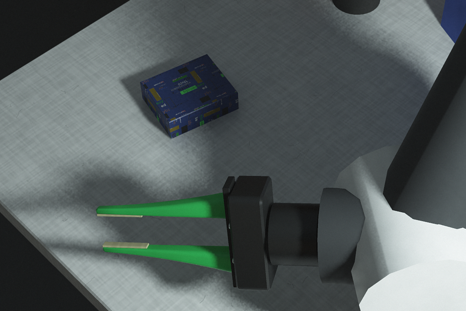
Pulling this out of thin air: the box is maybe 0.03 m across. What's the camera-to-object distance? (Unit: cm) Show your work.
Real size ≈ 9.0 cm
Endpoints: (152, 112), (226, 78)
Size in pixels = √((226 - 152)² + (112 - 78)²) = 81 px
Focal length ≈ 910 px
Depth = focal length · real size / size in pixels = 910 · 9.0 / 81 = 101.1 cm
